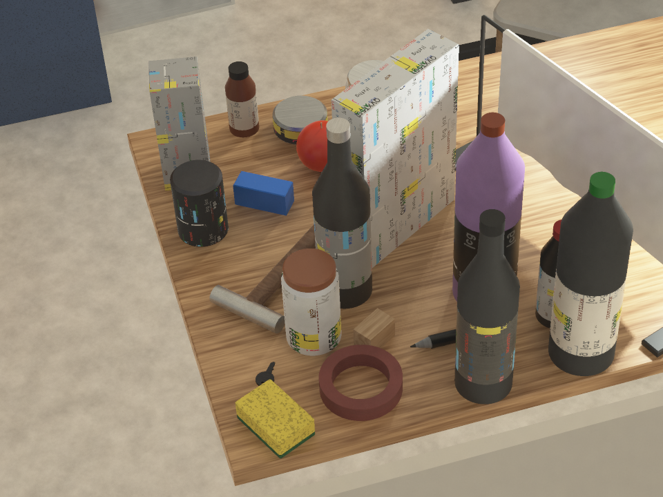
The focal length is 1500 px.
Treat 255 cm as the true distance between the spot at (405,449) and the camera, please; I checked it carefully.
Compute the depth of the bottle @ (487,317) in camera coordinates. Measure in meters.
approx. 1.52 meters
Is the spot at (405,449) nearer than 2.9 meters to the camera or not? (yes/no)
yes
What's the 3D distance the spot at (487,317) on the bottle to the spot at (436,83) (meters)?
approx. 0.3 meters
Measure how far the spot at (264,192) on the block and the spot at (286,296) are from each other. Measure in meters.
approx. 0.24 meters
